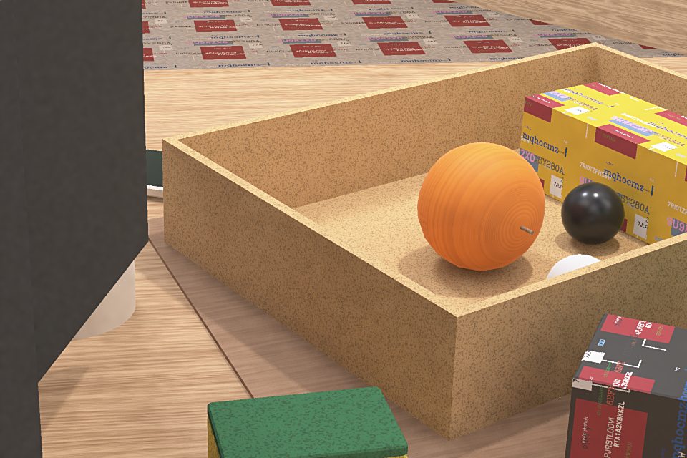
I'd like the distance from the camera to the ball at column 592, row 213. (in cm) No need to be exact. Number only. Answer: 101
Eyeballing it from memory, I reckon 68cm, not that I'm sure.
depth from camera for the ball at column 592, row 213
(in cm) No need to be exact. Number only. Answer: 101
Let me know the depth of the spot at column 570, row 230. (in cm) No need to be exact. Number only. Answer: 102
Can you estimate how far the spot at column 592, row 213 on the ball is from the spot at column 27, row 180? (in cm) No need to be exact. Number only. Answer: 45
